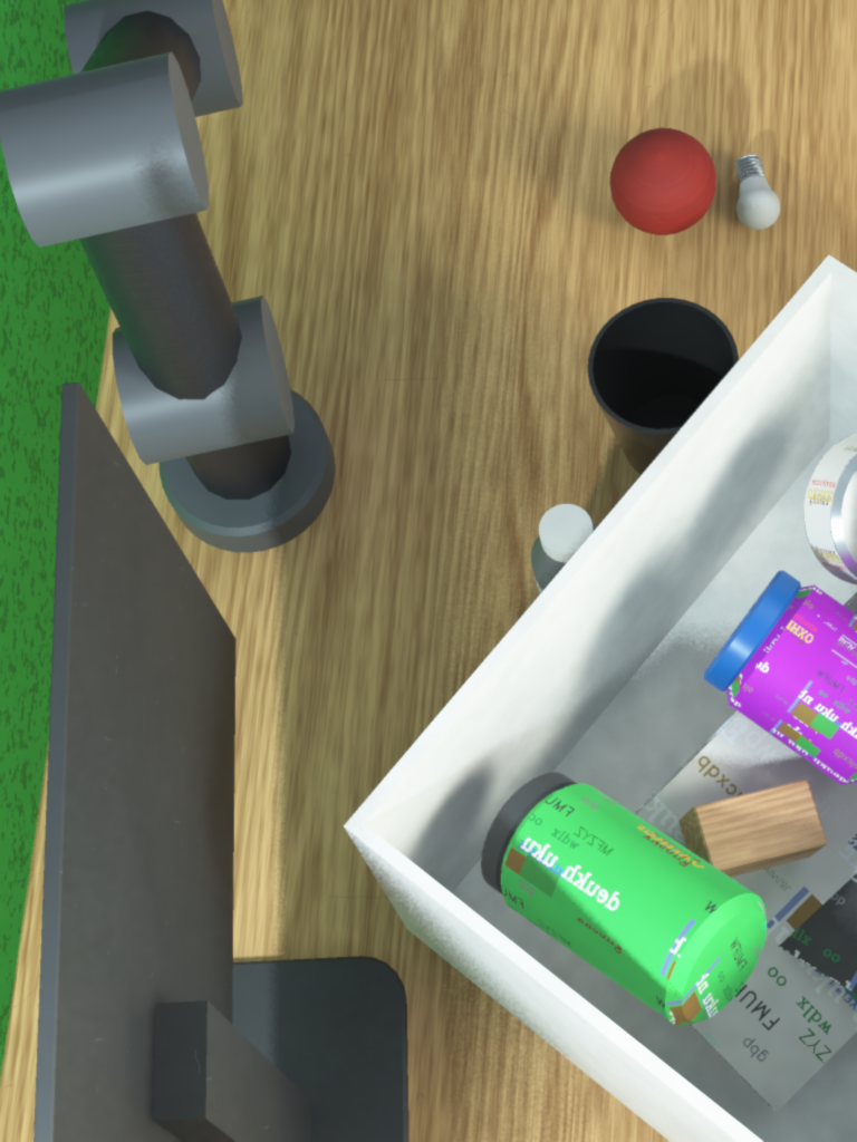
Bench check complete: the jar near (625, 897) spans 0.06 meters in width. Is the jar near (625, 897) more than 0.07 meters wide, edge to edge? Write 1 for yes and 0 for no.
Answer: 0
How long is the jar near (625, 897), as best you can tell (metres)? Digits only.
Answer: 0.12
